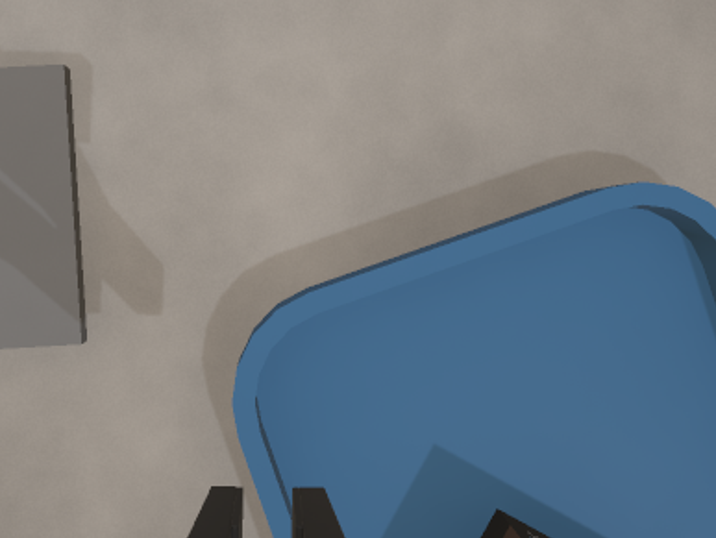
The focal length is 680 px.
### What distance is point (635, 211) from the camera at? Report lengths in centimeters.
24 centimetres.

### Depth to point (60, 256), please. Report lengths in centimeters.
21 centimetres.

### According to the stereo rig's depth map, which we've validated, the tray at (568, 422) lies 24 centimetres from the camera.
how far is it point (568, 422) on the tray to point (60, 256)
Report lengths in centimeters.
18 centimetres.

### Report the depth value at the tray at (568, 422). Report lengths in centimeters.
24 centimetres.

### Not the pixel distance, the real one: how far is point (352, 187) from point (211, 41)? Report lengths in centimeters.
7 centimetres.

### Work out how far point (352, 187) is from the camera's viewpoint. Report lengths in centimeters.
23 centimetres.

